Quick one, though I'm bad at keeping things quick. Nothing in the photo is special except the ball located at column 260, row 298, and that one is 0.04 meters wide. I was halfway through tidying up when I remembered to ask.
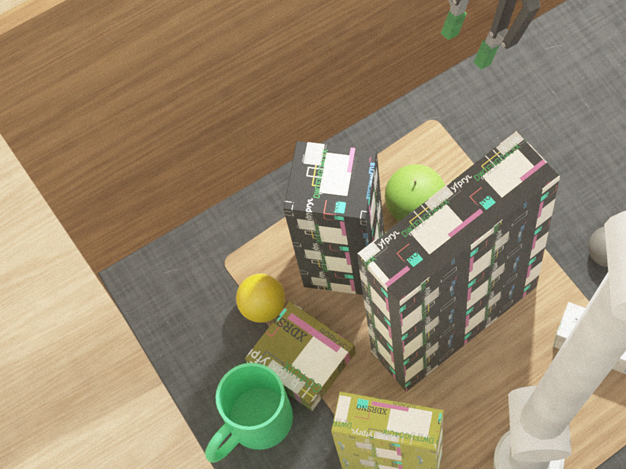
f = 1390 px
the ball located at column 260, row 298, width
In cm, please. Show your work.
True span = 4.0 cm (as stated)
So the width is 4.0 cm.
